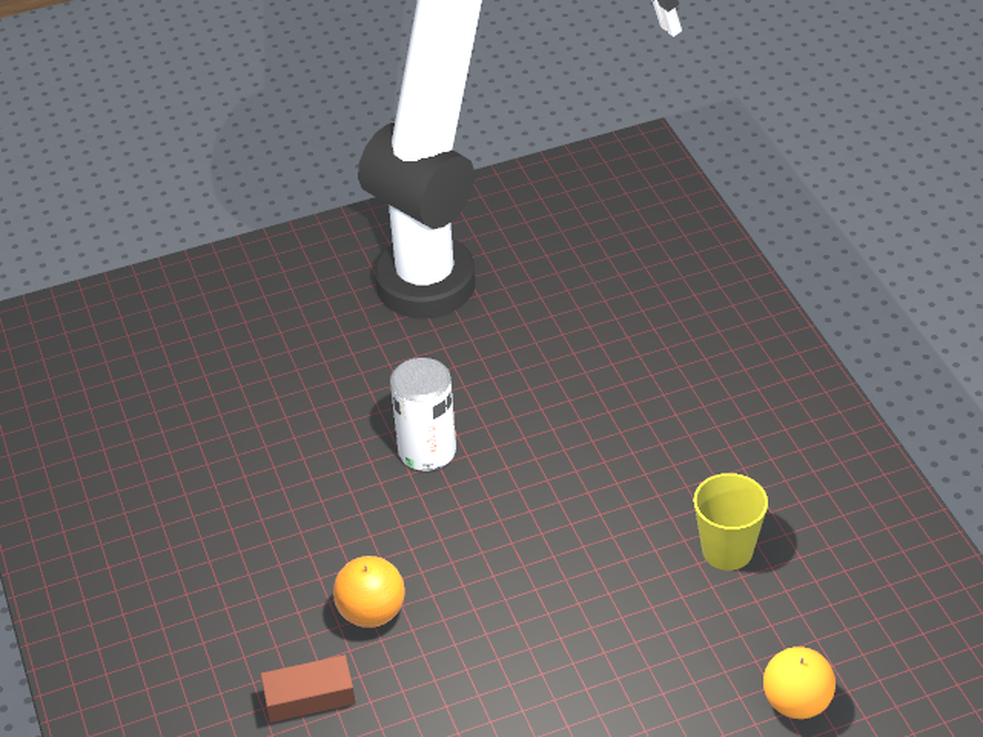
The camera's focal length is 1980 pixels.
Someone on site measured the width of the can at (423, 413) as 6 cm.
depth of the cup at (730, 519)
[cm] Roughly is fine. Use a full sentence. In camera coordinates, the cup at (730, 519) has a depth of 205 cm.
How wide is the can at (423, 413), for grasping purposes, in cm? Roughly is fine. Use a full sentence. The can at (423, 413) measures 6 cm across.
